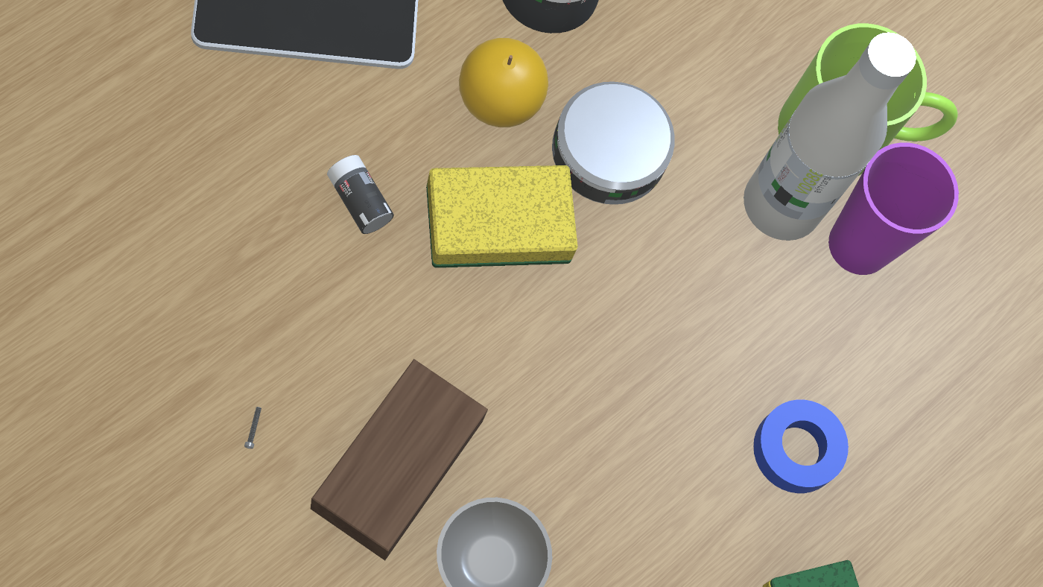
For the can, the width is 84 millimeters.
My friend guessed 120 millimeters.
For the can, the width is 84 millimeters.
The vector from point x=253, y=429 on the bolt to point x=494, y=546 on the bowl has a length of 178 millimeters.
